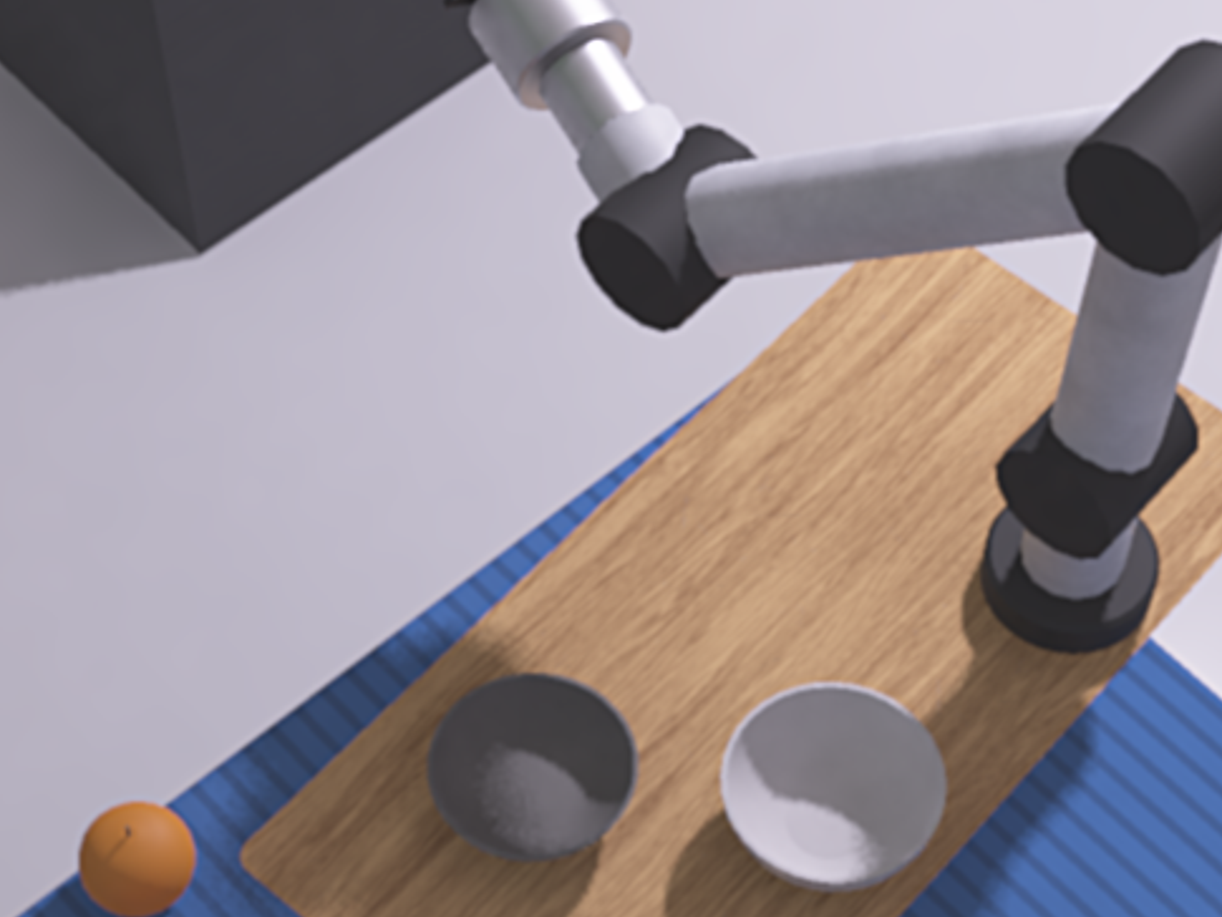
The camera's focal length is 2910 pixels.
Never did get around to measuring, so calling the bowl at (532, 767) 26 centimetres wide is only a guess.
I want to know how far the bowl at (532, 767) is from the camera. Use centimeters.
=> 185 centimetres.
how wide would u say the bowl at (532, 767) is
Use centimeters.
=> 13 centimetres.
